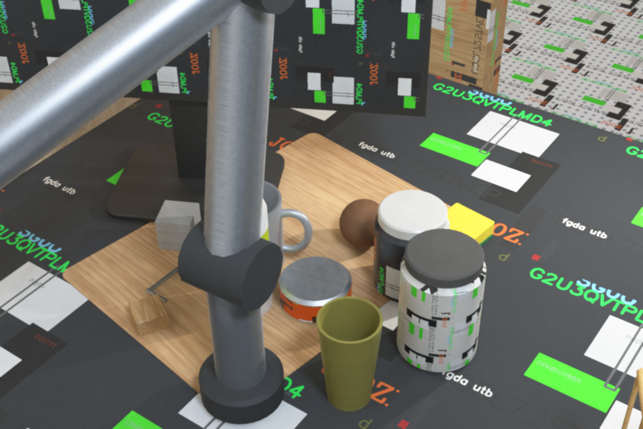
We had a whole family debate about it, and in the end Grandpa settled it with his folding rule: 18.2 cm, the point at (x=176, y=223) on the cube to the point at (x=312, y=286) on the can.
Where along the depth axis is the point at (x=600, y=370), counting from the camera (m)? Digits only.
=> 0.945
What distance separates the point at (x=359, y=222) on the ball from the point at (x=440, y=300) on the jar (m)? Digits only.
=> 0.204
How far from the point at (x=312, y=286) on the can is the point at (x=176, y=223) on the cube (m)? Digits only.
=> 0.182
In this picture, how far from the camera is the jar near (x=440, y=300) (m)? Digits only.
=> 0.879
